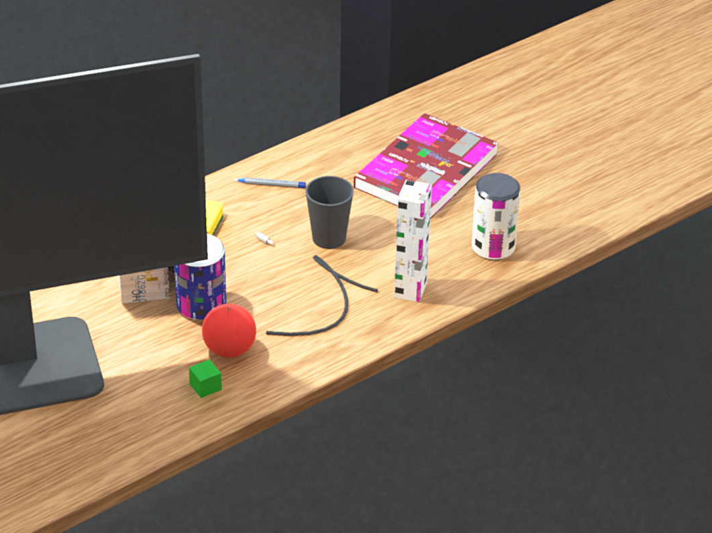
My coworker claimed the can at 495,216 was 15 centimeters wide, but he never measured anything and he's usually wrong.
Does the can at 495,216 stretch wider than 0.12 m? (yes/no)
no
